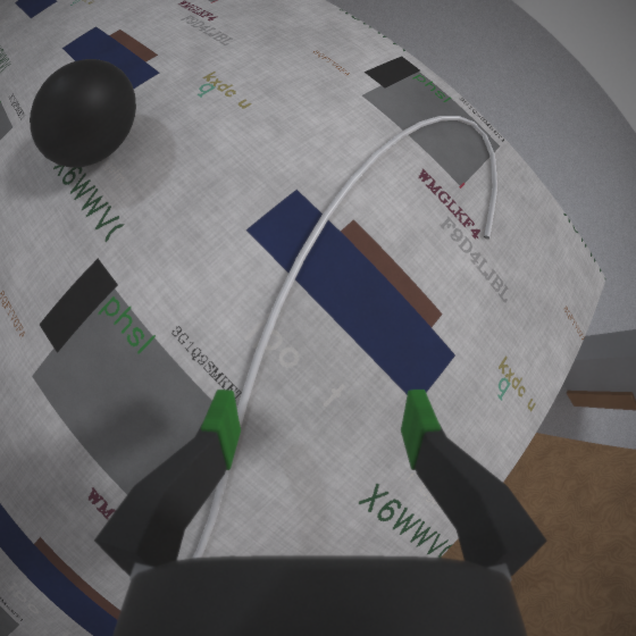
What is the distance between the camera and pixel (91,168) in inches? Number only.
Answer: 6.2
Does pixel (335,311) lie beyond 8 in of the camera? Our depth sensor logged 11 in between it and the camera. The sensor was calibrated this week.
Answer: yes
